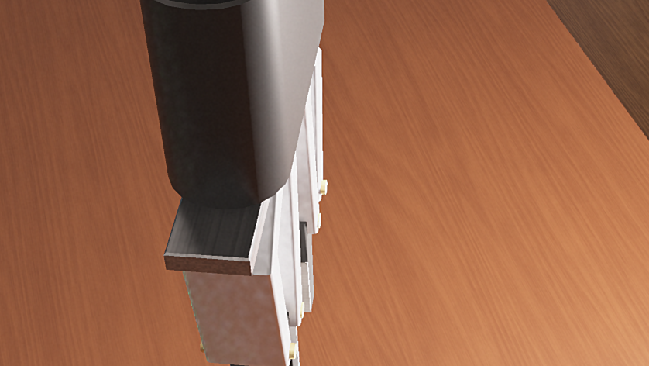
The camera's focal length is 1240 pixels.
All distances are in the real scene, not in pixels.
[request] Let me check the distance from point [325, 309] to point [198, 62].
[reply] 63.5 centimeters.
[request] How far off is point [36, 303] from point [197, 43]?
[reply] 67.6 centimeters.
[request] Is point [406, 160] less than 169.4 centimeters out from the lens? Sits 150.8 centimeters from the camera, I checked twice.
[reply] Yep.
